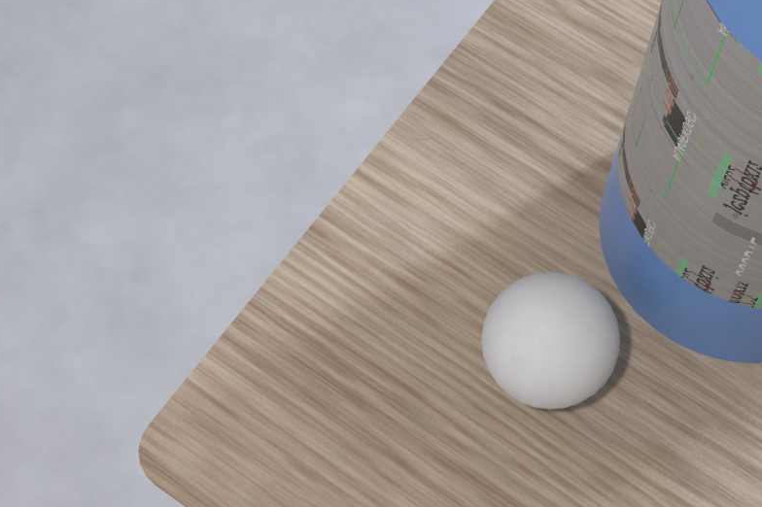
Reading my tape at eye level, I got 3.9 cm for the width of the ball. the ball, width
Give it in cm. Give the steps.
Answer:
Actual size = 3.9 cm (from the question)
So the width is 3.9 cm.
